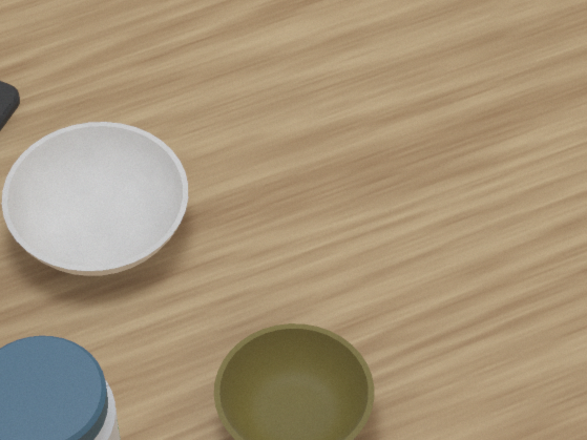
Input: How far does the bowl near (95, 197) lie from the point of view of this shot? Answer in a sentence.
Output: Along the camera's viewing axis, the bowl near (95, 197) is 106.9 cm out.
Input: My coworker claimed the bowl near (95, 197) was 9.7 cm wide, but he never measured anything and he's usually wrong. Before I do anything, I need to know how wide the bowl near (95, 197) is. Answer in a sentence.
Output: Width-wise, the bowl near (95, 197) comes in at 10 cm.
